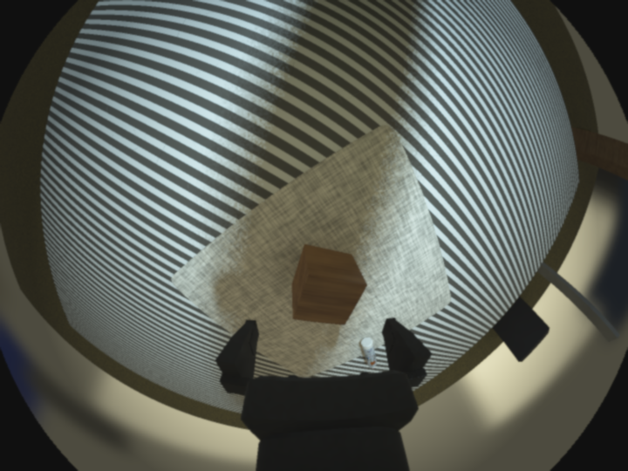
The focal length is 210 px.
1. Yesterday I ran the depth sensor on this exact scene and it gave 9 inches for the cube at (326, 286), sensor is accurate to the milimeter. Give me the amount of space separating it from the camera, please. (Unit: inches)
9 inches
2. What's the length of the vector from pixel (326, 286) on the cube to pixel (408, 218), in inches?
6.3 inches
